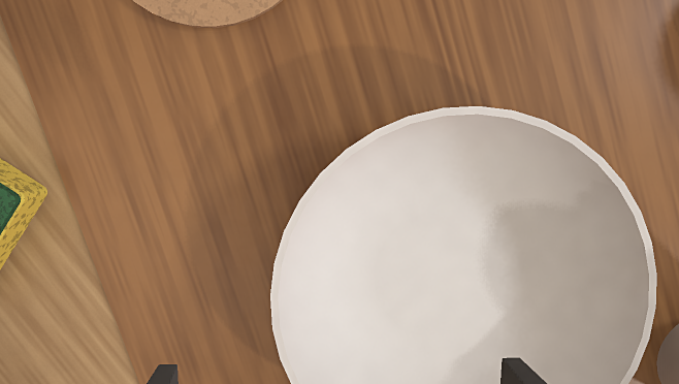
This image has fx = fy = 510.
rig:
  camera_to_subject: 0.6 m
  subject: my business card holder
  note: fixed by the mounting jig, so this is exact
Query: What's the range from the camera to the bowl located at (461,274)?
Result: 0.237 m.
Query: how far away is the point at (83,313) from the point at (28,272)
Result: 0.032 m.
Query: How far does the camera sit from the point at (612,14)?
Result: 0.231 m.
